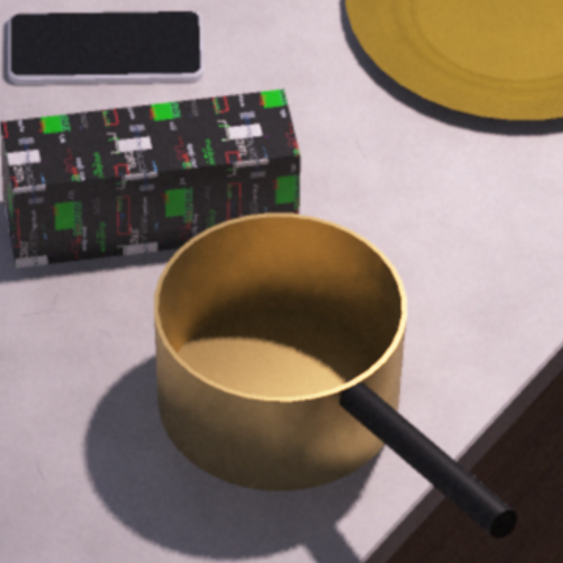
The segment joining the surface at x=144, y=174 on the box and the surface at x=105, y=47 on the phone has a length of 0.2 meters.
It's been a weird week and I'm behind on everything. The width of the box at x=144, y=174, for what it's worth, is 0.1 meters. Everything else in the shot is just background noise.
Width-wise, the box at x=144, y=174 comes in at 0.1 meters.
